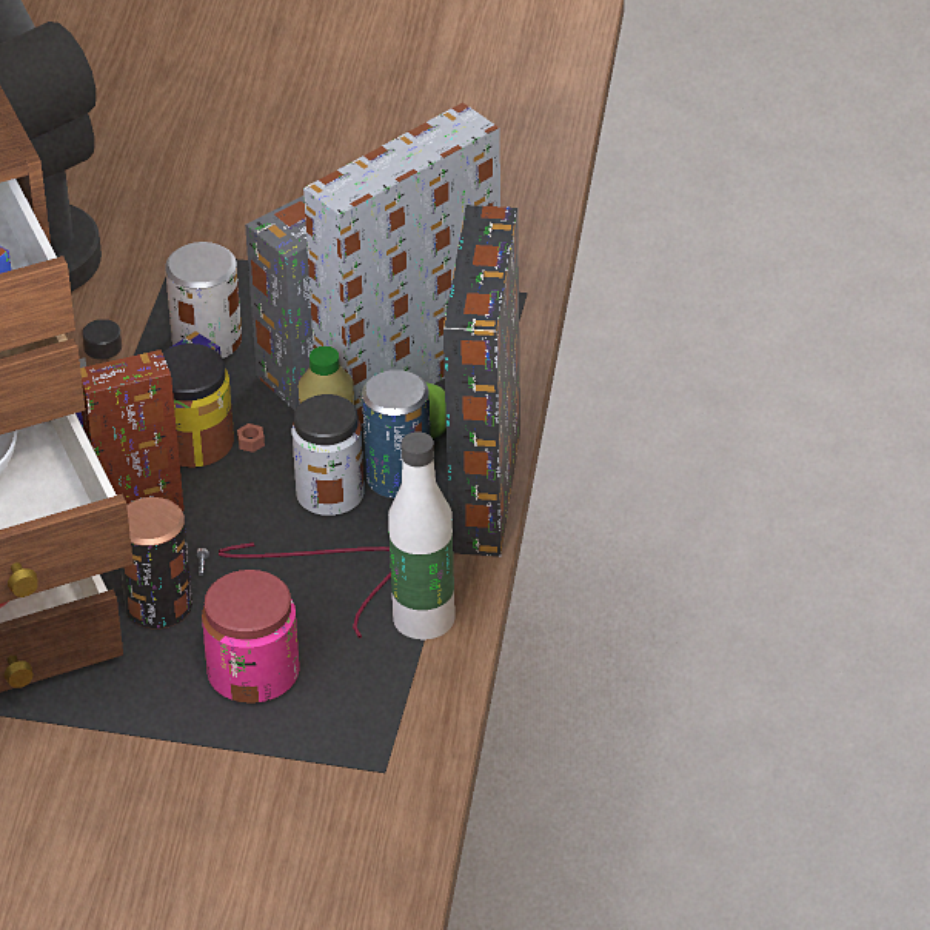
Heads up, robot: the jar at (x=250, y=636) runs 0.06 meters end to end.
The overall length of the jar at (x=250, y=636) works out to 0.06 meters.
